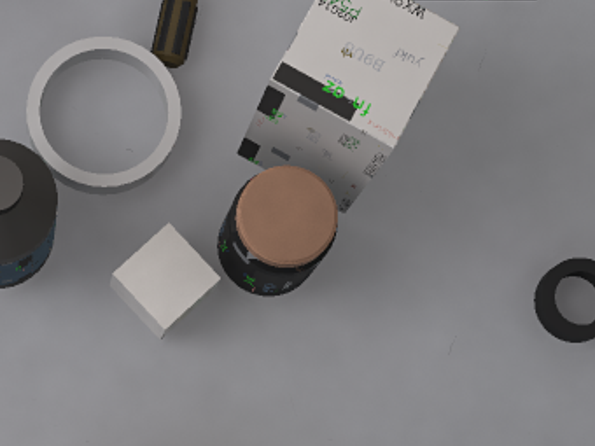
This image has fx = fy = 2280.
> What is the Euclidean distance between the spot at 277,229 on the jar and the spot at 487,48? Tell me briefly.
About 0.22 m.
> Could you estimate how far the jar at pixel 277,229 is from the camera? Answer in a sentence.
I'd estimate 1.25 m.
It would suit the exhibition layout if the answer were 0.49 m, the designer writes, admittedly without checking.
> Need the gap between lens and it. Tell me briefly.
Approximately 1.25 m.
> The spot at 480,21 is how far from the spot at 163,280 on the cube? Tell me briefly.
Close to 0.26 m.
